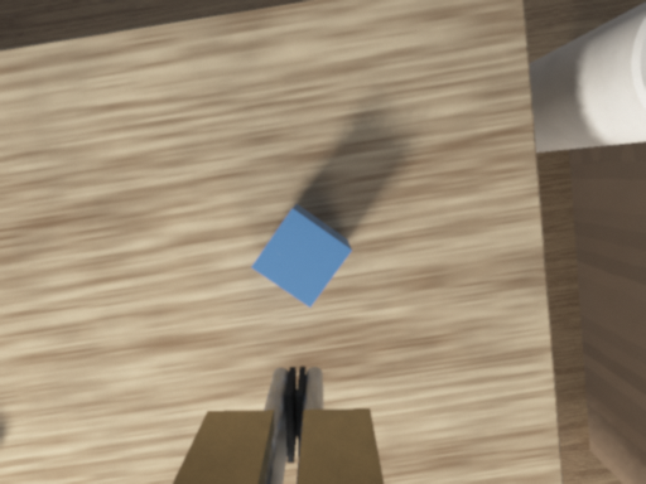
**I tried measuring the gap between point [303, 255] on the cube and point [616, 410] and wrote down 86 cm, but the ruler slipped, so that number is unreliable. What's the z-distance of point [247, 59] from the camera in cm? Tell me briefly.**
Close to 27.7 cm.

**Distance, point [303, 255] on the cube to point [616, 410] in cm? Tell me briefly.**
Close to 89.3 cm.

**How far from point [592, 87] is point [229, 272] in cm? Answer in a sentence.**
My estimate is 27.3 cm.

